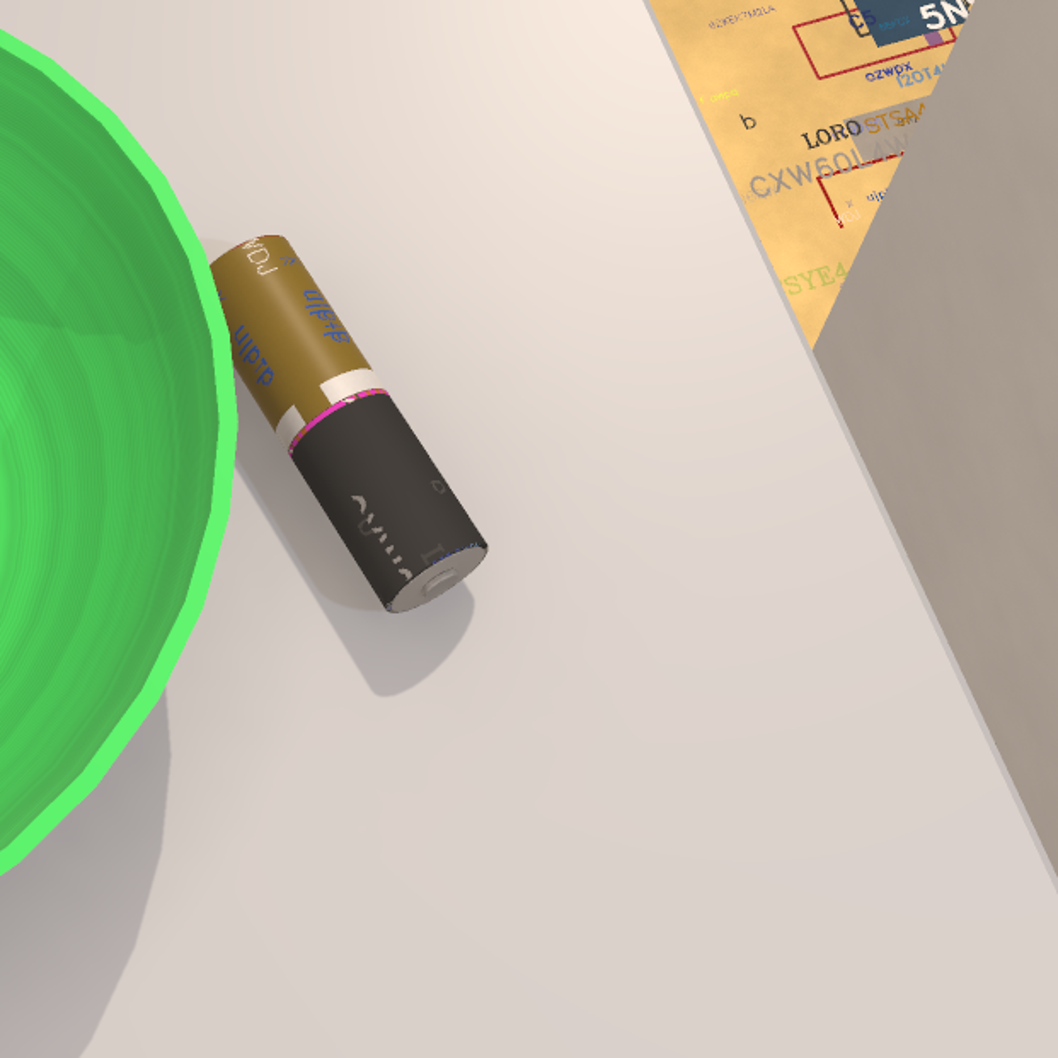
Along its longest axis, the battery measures 73mm.
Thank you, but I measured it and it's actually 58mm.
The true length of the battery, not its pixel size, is 58mm.
